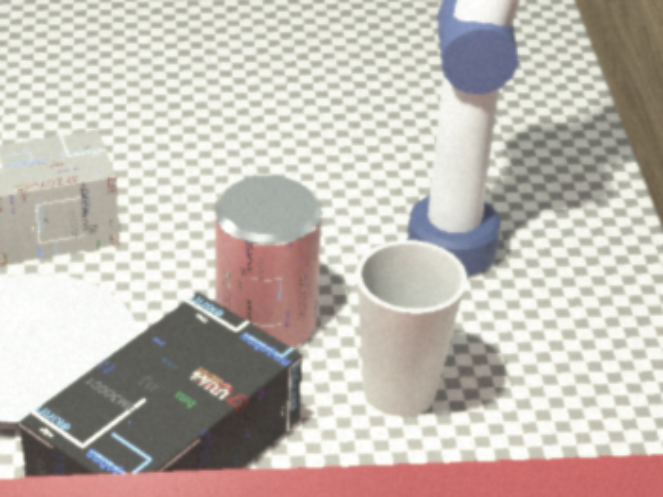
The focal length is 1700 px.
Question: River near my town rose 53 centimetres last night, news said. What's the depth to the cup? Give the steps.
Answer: Real span ≈ 11.7 cm
Edges: (411, 242), (411, 414)
Span in the image = 414 − 242 = 172 px
Depth = focal length × real span / span in the image = 1700 × 11.7 / 172 = 115.6 cm
